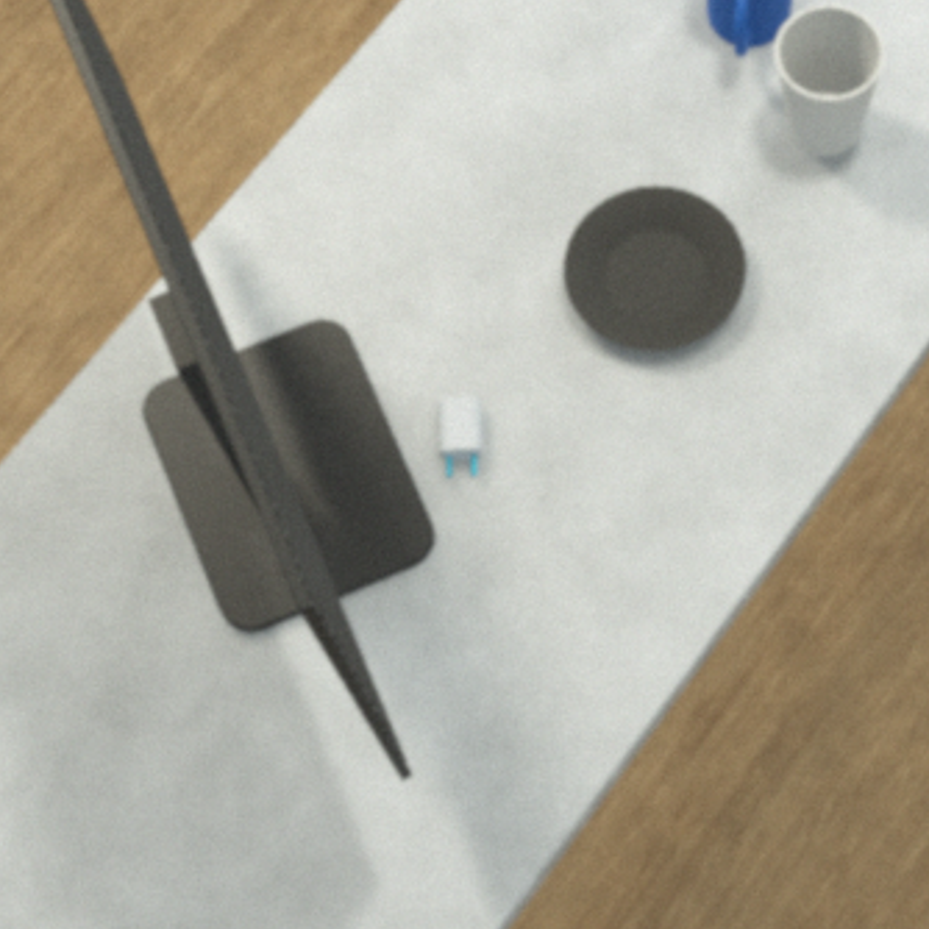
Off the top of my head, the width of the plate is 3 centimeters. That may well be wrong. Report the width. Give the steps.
Distance from the camera ≈ 175.7 cm
Opposite edges: (563, 268), (744, 268)
Apparent size = 744 − 563 = 181 px
Focal length ≈ 2250 px
Physical size = distance from the camera × apparent size / focal length = 175.7 × 181 / 2250 = 14.1 cm
